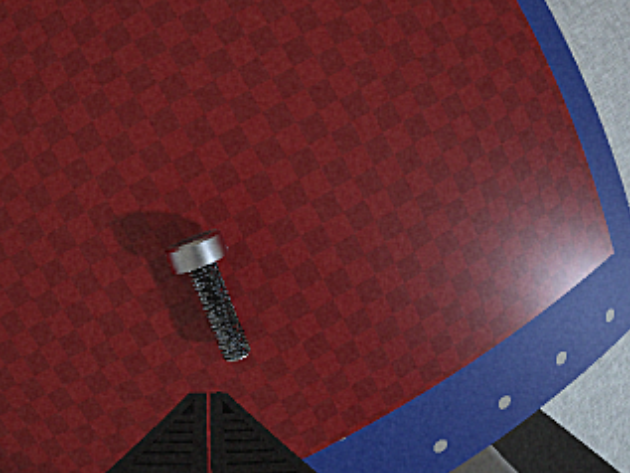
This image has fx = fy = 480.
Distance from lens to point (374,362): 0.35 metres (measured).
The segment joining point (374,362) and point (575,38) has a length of 1.34 metres.
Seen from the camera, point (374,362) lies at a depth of 0.35 metres.
